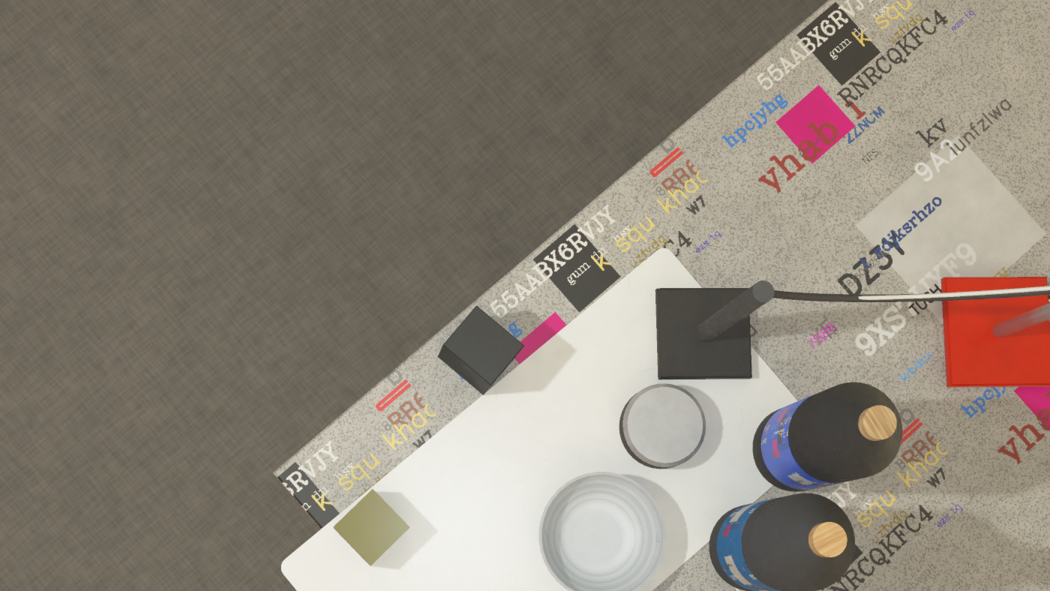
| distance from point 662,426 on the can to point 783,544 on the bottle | 27 cm |
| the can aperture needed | 9 cm |
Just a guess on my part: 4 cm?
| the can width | 9 cm |
